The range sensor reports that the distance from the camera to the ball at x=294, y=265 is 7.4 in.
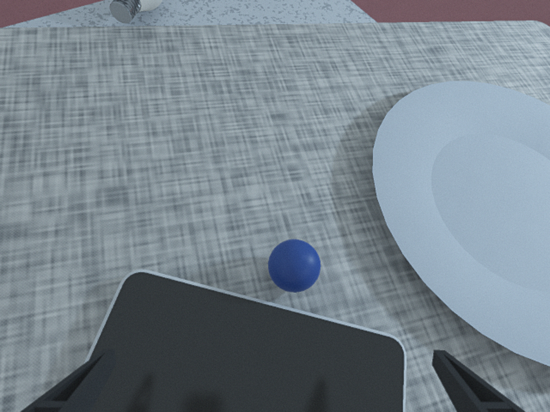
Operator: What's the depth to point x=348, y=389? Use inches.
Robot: 7.2 in.
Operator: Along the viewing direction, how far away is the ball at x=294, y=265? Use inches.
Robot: 7.4 in.
